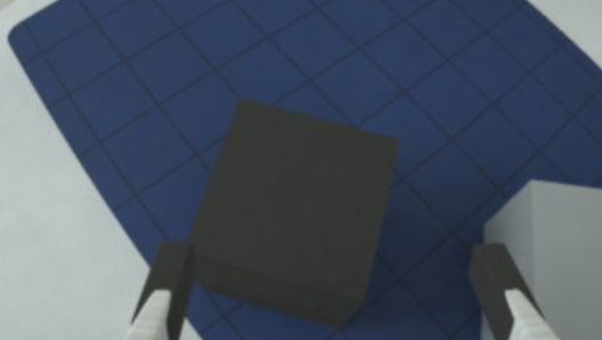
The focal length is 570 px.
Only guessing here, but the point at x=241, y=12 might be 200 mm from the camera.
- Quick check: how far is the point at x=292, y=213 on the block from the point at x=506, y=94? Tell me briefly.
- Around 127 mm, point to point.
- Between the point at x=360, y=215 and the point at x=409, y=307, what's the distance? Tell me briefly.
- About 57 mm.
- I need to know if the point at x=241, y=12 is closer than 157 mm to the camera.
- No.
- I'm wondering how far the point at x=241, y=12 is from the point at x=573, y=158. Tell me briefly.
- Approximately 155 mm.
